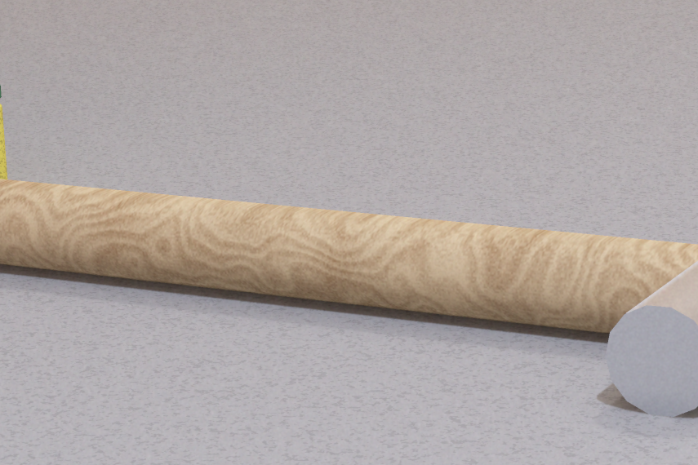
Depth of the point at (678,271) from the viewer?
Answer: That's 23.2 in.
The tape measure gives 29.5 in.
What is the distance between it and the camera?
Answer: It's 29.5 in away.
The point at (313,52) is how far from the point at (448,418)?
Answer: It comes to 24.3 in.
